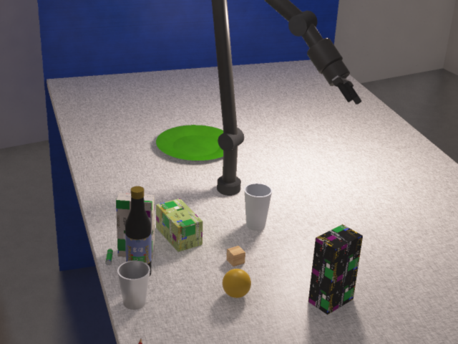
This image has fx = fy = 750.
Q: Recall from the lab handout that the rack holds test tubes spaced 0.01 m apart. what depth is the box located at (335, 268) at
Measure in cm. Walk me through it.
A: Physical span ≈ 20.3 cm
Edge pixels: (327, 314), (341, 225)
Span in pixels = sqrt((341 - 327)^2 + (314 - 225)^2) = 90 px
Distance = focal length * physical span / span in pixels = 750 * 20.3 / 90 = 169.2 cm
